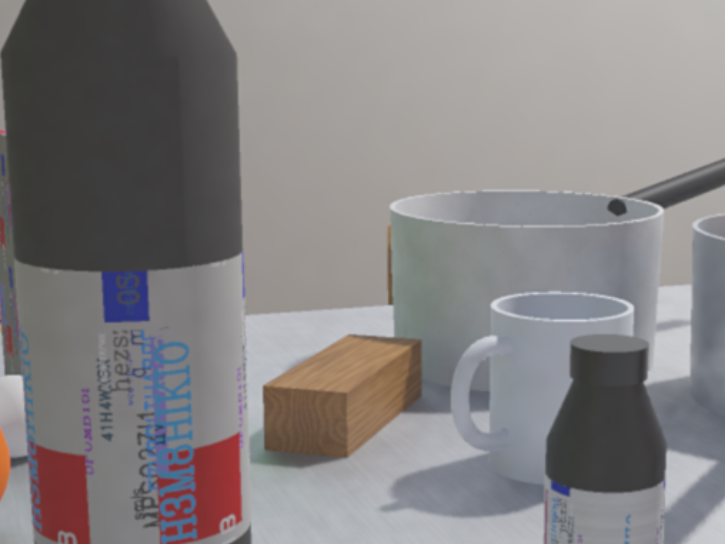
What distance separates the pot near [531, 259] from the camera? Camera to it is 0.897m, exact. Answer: 0.897m
